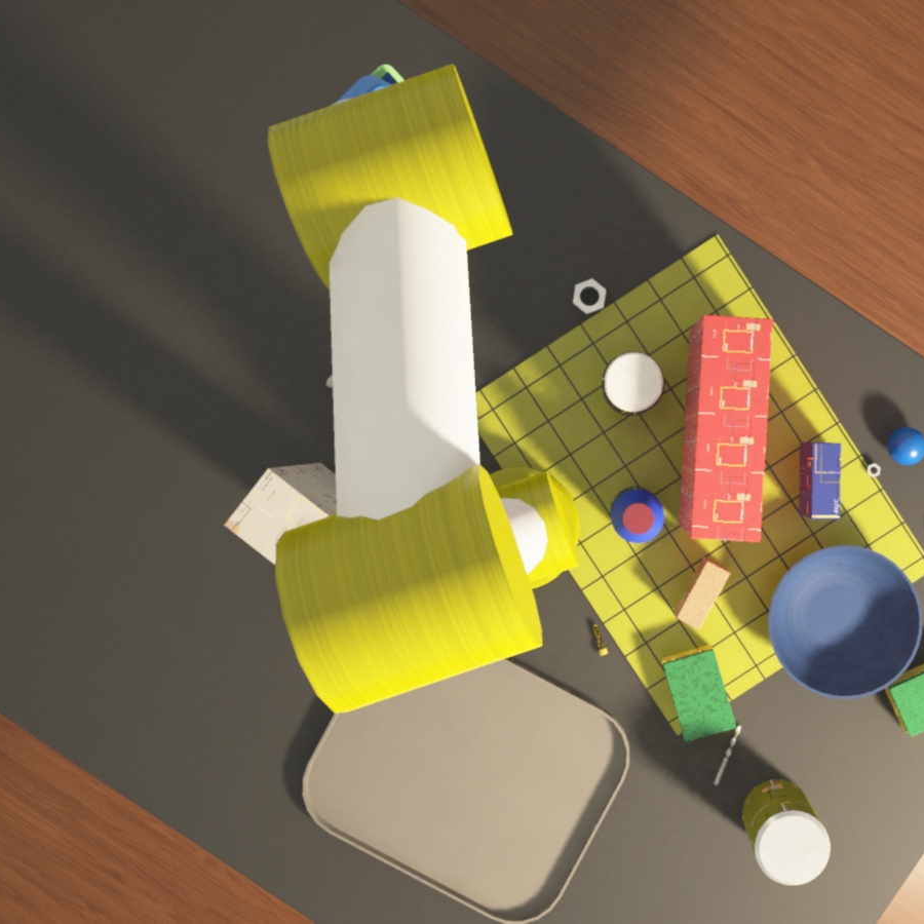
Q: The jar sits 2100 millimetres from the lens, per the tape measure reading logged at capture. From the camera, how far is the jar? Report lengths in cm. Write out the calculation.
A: Depth = 210.0 cm (given)
So the depth is 210.0 cm.
